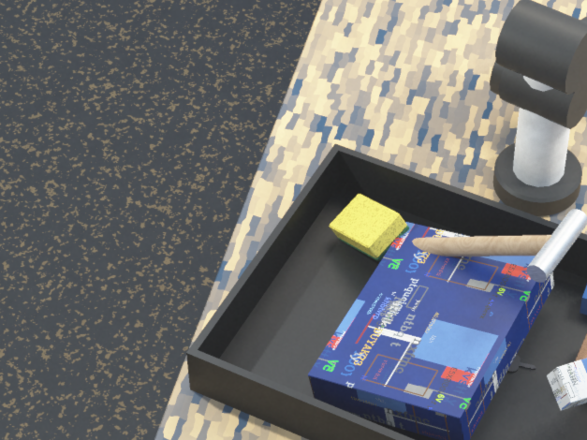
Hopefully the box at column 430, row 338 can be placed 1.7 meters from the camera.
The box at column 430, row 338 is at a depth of 2.1 meters.
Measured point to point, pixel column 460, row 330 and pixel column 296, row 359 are 0.2 meters apart.
